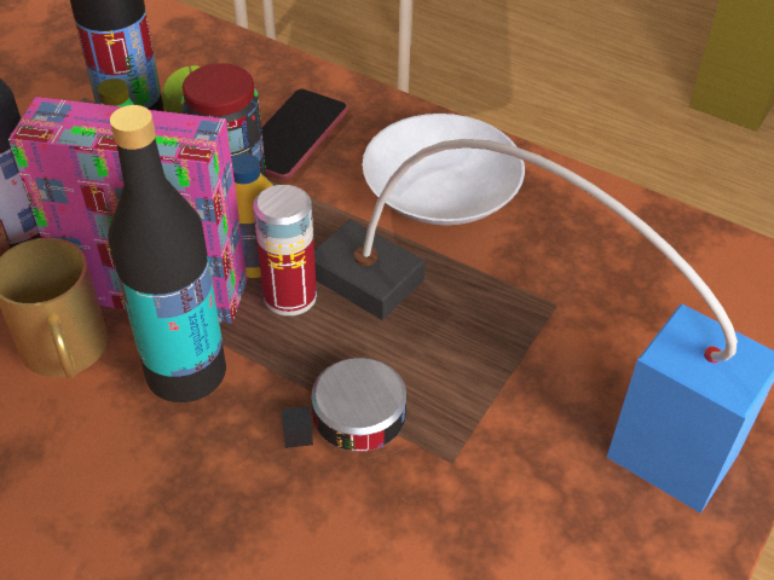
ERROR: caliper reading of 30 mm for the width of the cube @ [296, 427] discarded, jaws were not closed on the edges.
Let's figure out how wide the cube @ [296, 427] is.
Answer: about 25 mm
